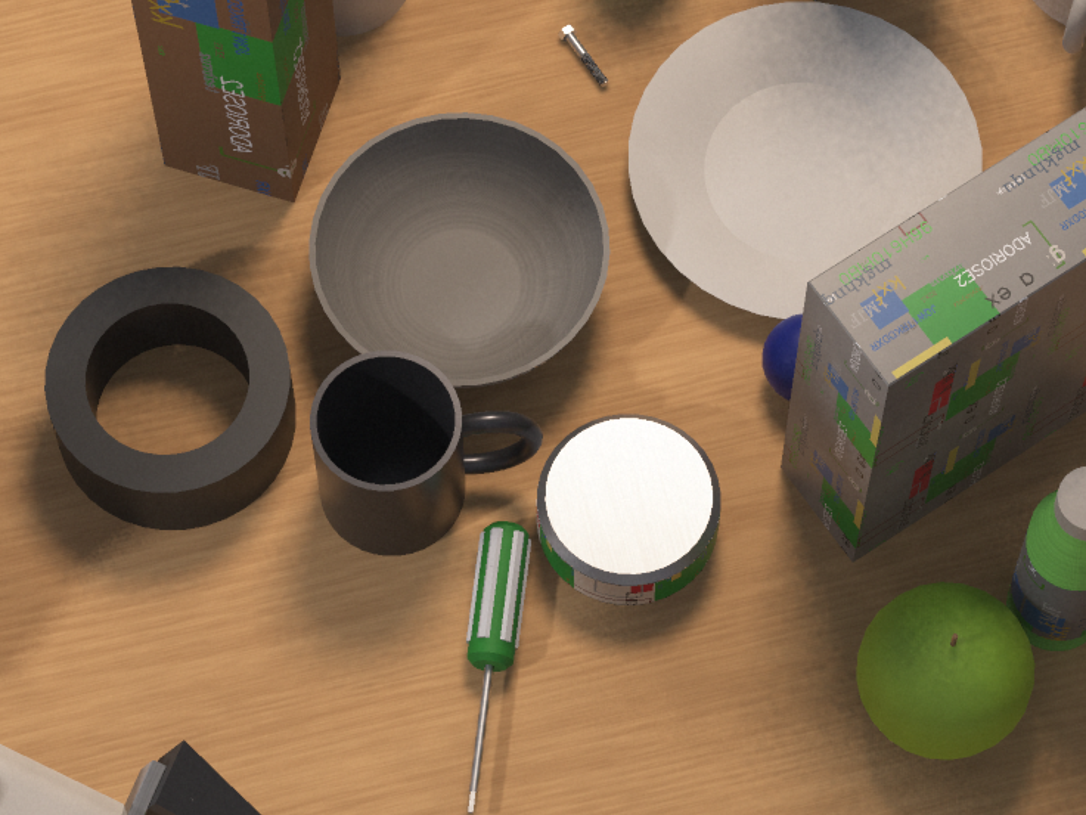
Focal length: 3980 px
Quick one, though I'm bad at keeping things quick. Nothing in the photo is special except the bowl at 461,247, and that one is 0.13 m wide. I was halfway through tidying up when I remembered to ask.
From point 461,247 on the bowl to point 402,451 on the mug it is 0.1 m.
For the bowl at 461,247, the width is 0.13 m.
